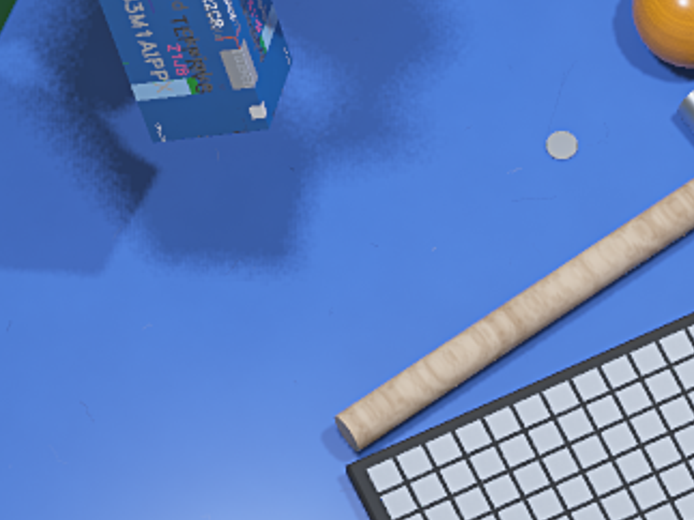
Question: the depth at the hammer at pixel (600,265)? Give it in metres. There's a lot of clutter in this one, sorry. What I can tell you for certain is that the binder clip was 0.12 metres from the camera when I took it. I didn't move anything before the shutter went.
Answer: 2.8

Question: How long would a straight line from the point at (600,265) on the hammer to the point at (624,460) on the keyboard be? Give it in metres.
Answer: 0.12

